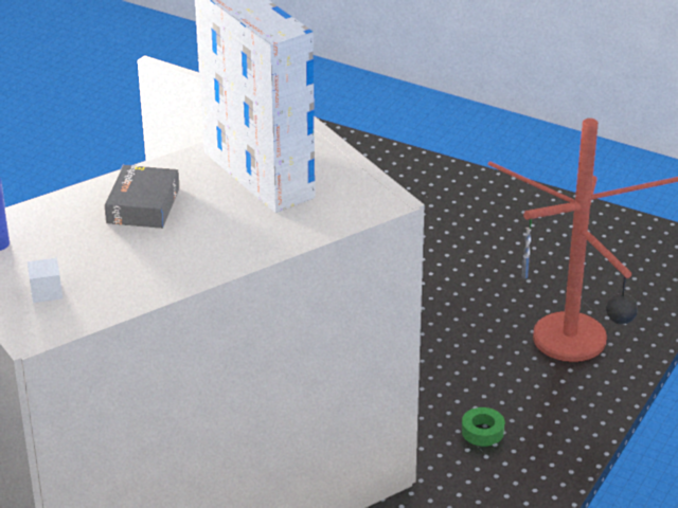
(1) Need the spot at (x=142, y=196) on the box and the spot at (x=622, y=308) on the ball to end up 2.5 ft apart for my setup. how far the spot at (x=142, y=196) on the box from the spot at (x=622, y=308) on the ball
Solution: ~2.3 ft
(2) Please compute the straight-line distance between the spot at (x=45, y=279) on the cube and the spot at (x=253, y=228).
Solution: ~0.9 ft
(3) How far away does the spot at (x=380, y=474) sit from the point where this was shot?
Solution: ~7.3 ft
